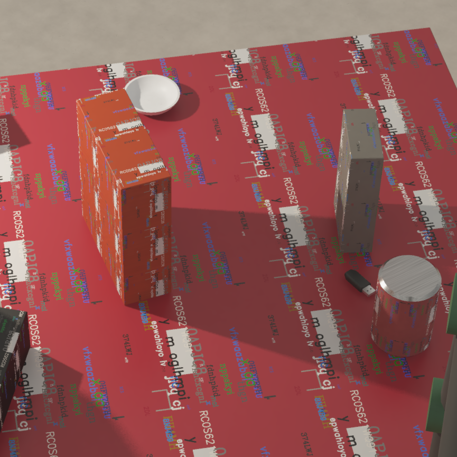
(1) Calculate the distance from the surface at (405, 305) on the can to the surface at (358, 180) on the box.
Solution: 0.18 m
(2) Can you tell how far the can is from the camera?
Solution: 1.92 m
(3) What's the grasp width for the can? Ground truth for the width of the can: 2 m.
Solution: Roughly 0.07 m. The 2 m figure must have the wrong number or unit.
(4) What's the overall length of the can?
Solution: 0.13 m
